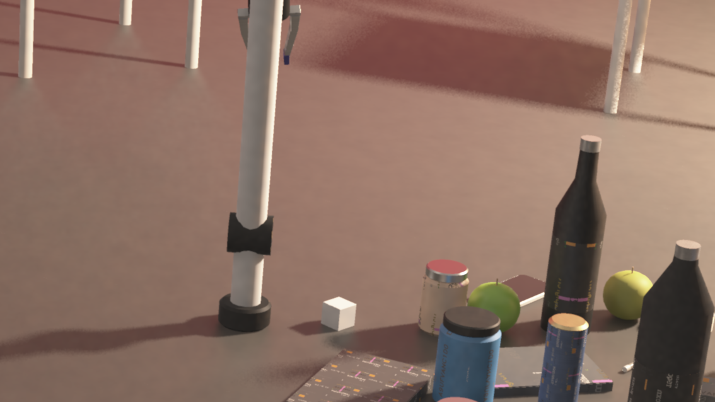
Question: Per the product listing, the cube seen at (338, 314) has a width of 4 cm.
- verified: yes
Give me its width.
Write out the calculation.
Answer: Physical span = 4.0 cm (given)
No estimate is needed, so the answer is 4.0 cm.
